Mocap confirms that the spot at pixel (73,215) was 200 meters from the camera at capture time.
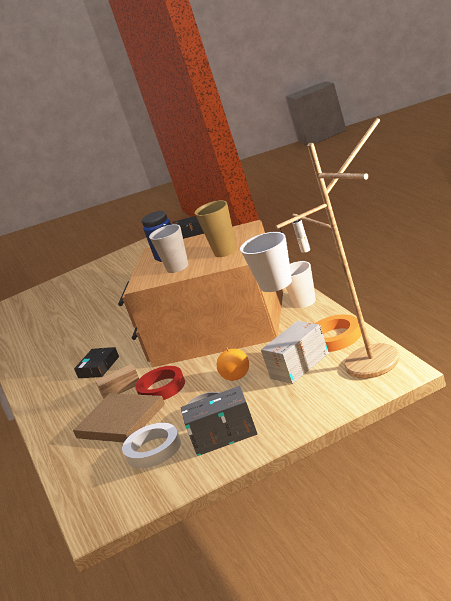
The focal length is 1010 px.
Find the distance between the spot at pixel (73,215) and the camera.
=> 200 meters can't be right. It looks like about 5.52 meters.
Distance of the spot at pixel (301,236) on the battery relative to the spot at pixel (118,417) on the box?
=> 0.53 meters
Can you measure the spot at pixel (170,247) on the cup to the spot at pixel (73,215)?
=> 3.44 meters
